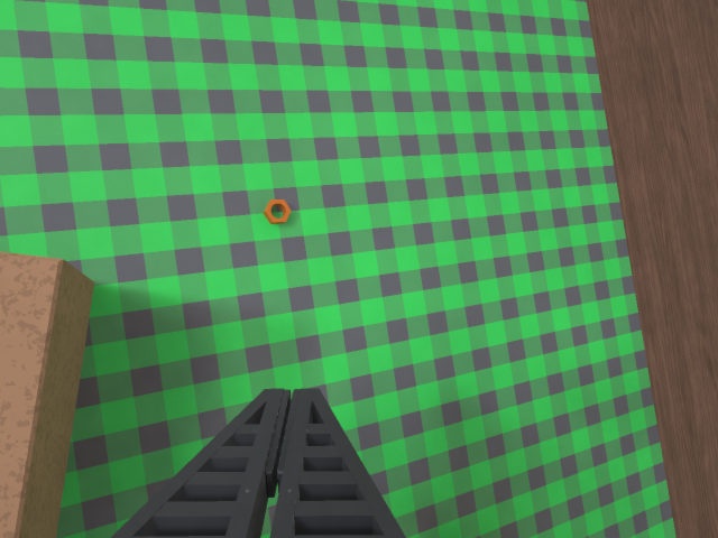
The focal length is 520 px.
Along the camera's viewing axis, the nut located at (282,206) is 8.8 in out.
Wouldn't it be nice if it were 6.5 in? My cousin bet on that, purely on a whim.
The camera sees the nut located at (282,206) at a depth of 8.8 in.
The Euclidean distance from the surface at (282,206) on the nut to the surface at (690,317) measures 53.9 in.
